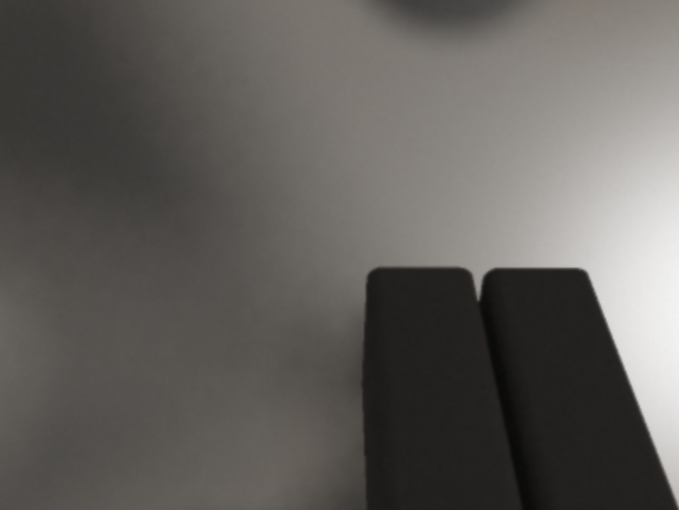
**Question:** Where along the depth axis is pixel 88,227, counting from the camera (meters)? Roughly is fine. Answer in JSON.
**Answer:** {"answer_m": 0.13}

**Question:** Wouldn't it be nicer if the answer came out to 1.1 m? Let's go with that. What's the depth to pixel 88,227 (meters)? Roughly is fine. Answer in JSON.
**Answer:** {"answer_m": 0.13}

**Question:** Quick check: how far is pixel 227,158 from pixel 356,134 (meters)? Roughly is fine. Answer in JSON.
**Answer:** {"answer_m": 0.02}

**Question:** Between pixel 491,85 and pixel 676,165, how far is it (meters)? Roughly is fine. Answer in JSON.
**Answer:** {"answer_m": 0.03}

